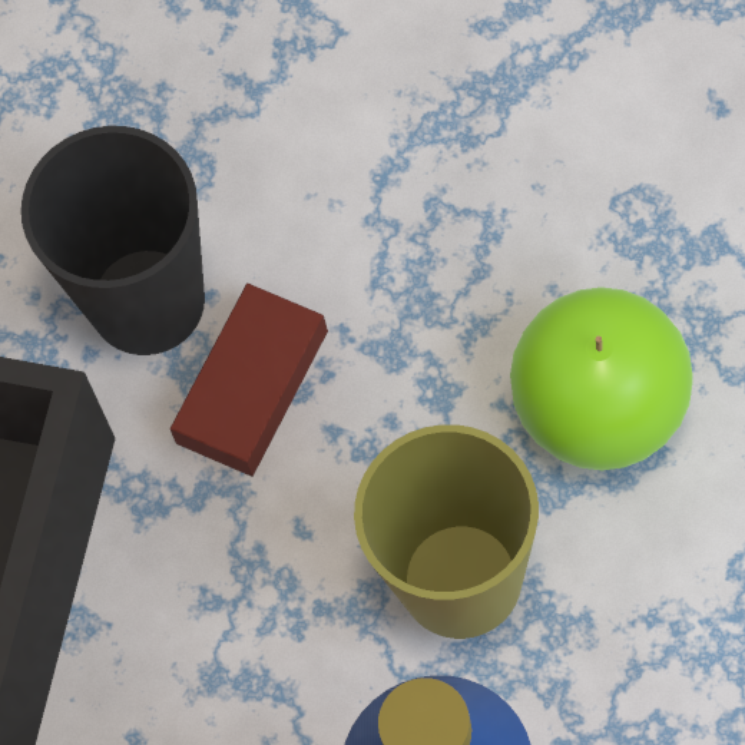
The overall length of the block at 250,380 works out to 7 centimetres.
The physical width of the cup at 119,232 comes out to 6 centimetres.
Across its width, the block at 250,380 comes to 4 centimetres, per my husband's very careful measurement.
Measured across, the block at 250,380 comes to 4 centimetres.
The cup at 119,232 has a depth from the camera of 148 centimetres.
